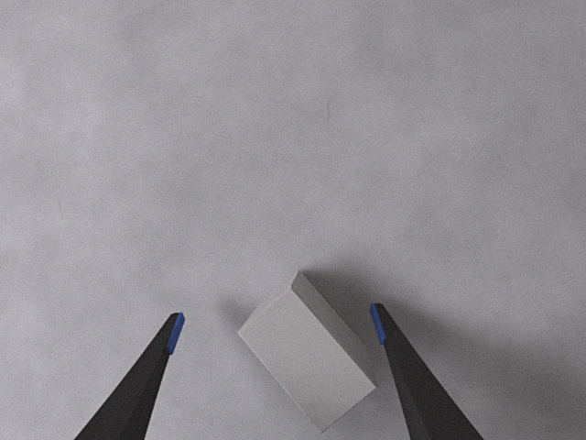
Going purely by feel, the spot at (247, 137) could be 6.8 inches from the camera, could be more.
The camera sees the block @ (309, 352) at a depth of 4.4 inches.
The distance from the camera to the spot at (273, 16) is 6.2 inches.
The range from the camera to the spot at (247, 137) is 6.3 inches.
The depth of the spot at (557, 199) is 5.5 inches.
